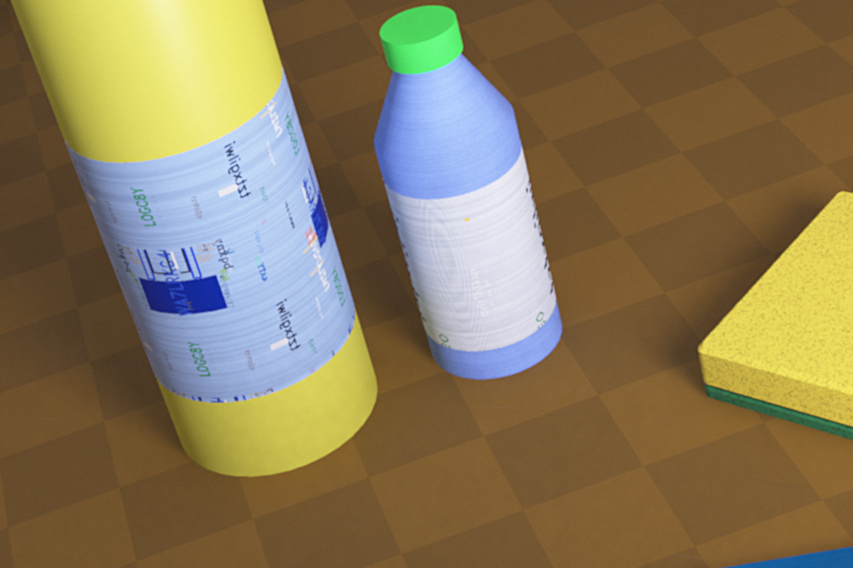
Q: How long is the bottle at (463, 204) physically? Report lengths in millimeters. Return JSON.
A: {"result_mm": 159}
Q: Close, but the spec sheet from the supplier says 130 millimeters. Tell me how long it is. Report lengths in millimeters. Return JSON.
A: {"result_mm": 130}
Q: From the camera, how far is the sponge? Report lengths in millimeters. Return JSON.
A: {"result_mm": 576}
